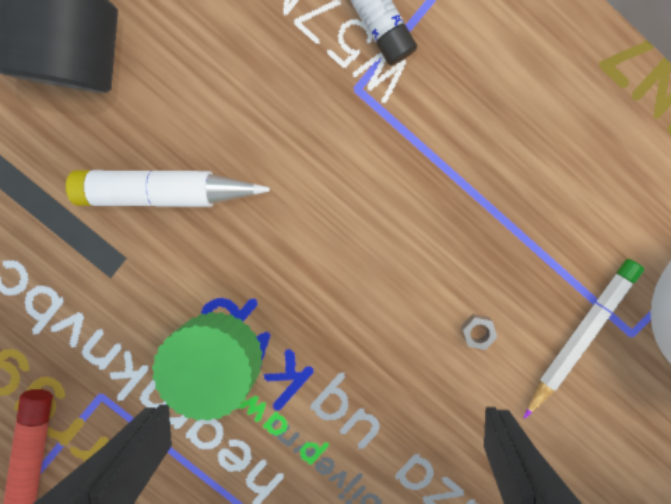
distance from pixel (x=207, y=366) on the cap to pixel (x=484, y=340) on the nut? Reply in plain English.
Measured point to point, pixel (x=207, y=366) on the cap and pixel (x=484, y=340) on the nut are 0.143 m apart.
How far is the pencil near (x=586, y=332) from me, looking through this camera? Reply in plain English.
Measured from the camera, the pencil near (x=586, y=332) is 0.285 m away.
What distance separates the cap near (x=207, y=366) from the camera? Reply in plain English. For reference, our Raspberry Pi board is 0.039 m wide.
The range from the camera to the cap near (x=207, y=366) is 0.287 m.
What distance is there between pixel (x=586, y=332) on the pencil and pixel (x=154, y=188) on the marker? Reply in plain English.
The vector from pixel (x=586, y=332) on the pencil to pixel (x=154, y=188) on the marker has a length of 0.231 m.
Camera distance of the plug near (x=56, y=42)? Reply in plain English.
The plug near (x=56, y=42) is at a depth of 0.252 m.
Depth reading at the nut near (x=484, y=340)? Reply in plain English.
The range from the camera to the nut near (x=484, y=340) is 0.294 m.
